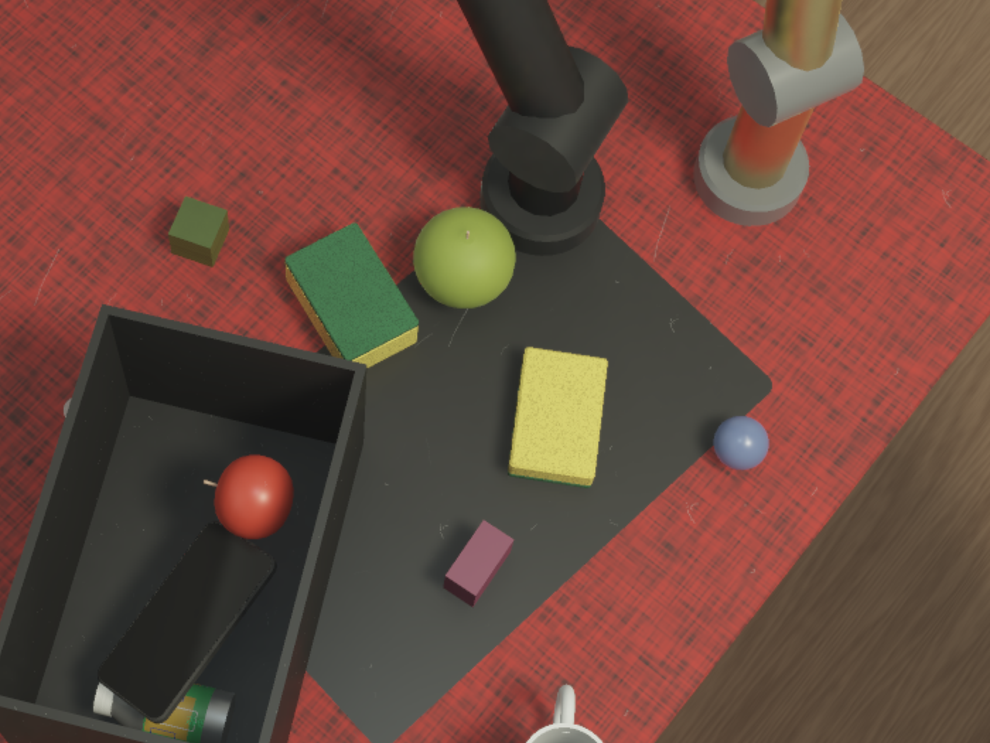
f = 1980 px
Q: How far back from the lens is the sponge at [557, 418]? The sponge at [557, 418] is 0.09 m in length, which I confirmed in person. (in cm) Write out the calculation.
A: Physical size = 9.0 cm (from the question)
Edges: (549, 481), (567, 352)
Size in the image = sqrt((567 - 549)**2 + (481 - 352)**2) = 130 px
Distance = focal length * physical size / size in the image = 1980 * 9.0 / 130 = 137.1 cm
